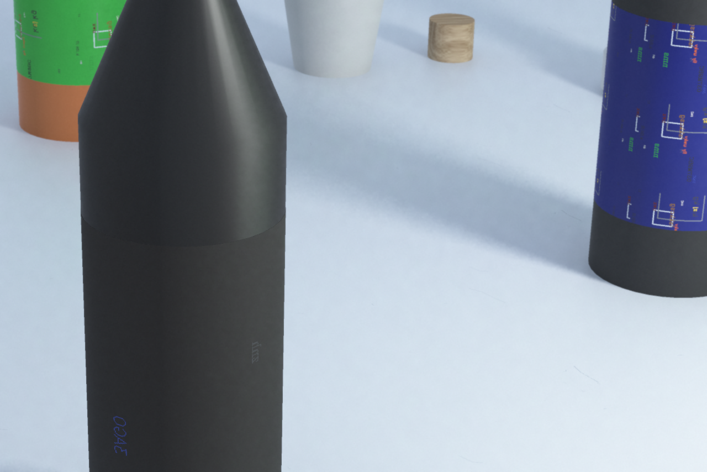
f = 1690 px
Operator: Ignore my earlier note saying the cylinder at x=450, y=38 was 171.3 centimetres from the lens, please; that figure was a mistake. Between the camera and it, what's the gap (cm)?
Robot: 134cm
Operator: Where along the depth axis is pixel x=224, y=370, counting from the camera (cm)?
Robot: 61.9cm
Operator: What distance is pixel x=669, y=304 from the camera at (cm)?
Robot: 92.8cm
